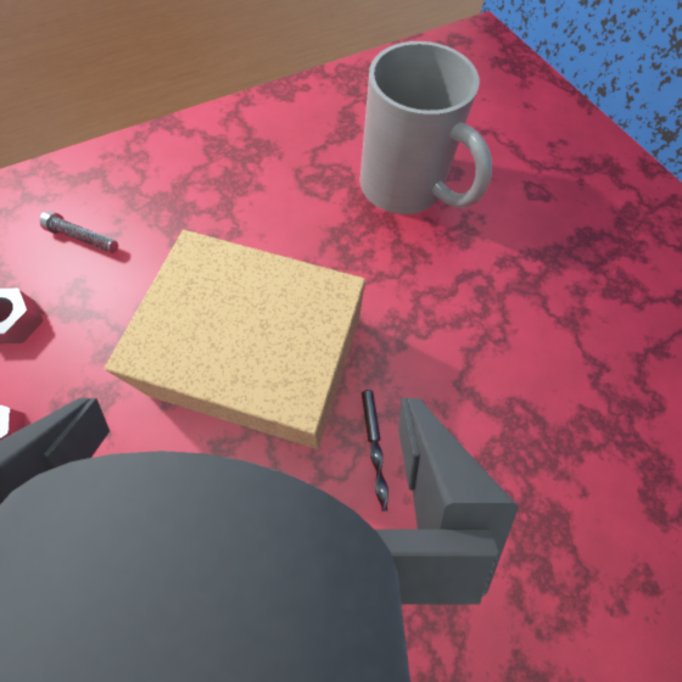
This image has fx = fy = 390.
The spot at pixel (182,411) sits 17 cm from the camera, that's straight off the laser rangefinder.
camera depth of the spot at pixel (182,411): 17 cm
